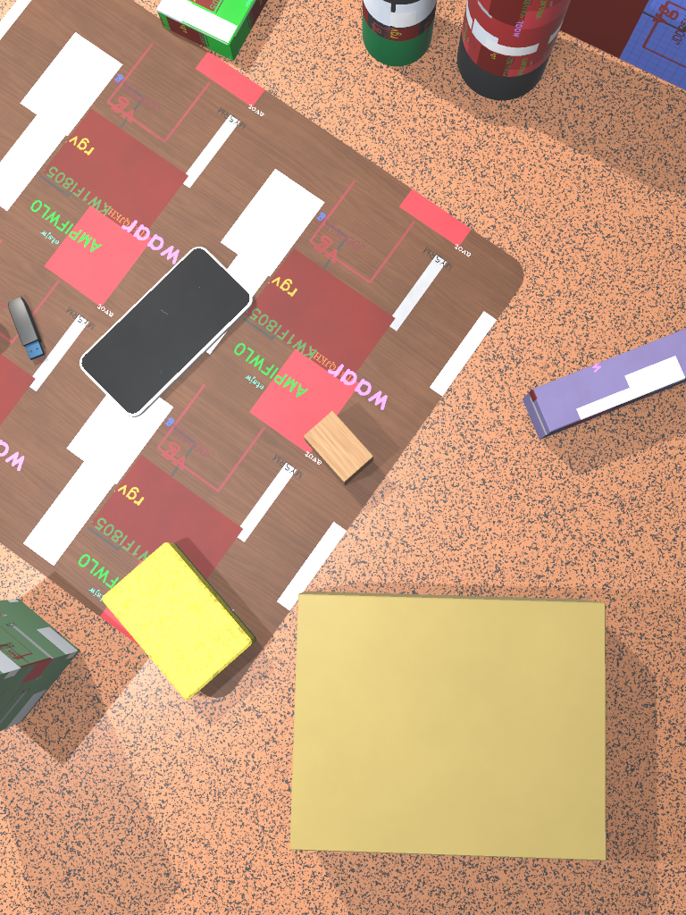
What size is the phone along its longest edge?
roughly 14.2 cm
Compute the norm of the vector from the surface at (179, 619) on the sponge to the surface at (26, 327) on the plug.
roughly 27.3 cm
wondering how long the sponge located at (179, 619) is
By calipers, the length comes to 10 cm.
10 cm
